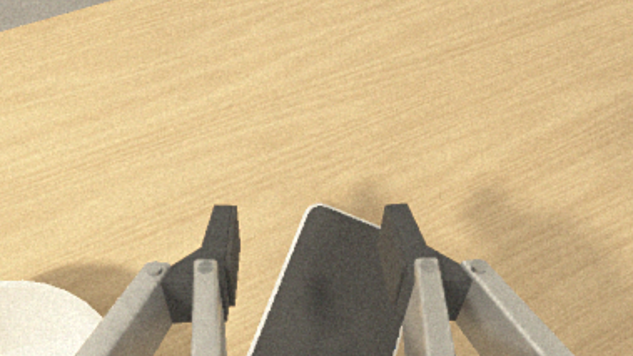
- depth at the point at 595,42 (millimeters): 333
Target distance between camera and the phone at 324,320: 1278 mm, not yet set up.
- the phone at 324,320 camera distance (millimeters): 227
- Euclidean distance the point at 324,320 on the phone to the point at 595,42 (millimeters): 275
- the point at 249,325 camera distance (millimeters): 228
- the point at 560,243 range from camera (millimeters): 273
